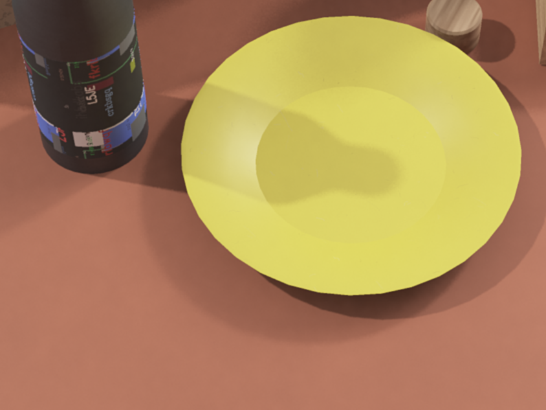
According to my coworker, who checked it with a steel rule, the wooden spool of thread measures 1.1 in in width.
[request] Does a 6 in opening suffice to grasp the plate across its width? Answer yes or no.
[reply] no
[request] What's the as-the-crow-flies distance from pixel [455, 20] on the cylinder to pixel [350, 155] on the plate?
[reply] 4 in
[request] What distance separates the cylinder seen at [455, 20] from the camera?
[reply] 39 in
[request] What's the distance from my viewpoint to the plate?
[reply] 38 in
